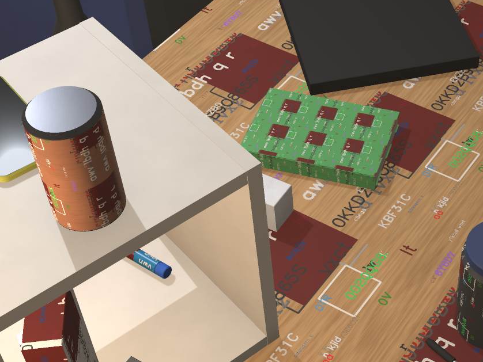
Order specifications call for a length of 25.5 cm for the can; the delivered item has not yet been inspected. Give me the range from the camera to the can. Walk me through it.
True size: about 13.2 cm
Endpoints: (53, 88), (100, 228)
Apparent size = sqrt((100 - 53)^2 + (228 - 88)^2) = 148 px
Focal length: about 990 px
Depth = focal length * true size / apparent size = 990 * 13.2 / 148 = 88.3 cm
